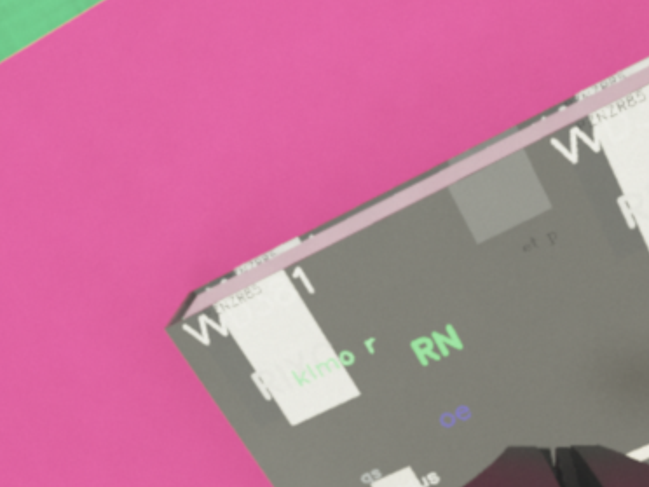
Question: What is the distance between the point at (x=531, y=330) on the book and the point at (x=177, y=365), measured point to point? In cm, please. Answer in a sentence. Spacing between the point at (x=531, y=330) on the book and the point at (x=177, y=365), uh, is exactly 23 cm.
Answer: Going straight from the point at (x=531, y=330) on the book to the point at (x=177, y=365) covers 23 cm.

